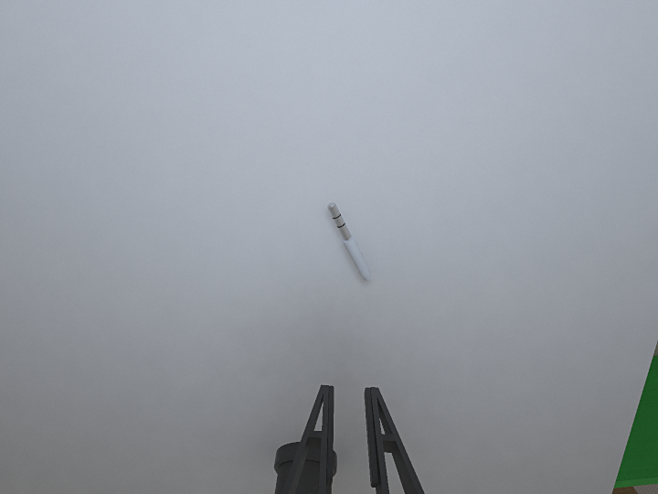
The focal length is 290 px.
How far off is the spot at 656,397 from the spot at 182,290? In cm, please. Roughly 229.4 cm.
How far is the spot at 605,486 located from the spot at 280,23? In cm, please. Estimated: 74.3 cm.
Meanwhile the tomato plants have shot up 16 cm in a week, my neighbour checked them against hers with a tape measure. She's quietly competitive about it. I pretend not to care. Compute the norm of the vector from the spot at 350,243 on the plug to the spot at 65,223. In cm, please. That's roughly 21.3 cm.
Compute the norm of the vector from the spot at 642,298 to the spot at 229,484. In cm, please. Close to 62 cm.
